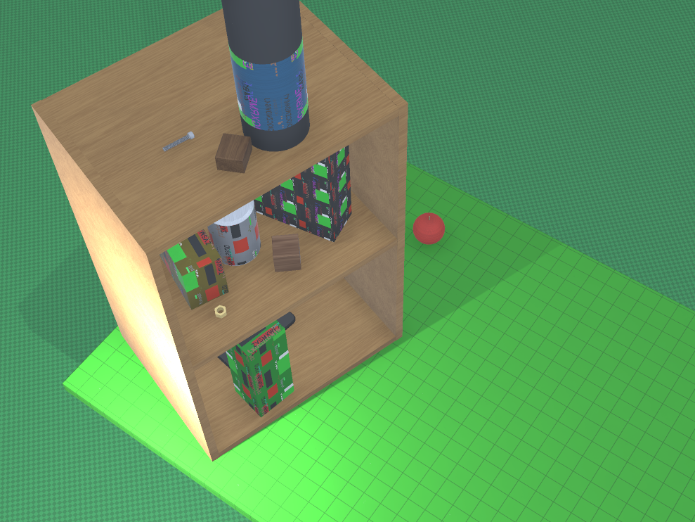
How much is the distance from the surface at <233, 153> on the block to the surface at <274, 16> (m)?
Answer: 0.21m
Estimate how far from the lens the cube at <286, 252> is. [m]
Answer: 1.591m
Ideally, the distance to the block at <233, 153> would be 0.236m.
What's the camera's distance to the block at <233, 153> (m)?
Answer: 1.339m
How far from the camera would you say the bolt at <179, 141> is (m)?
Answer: 1.379m
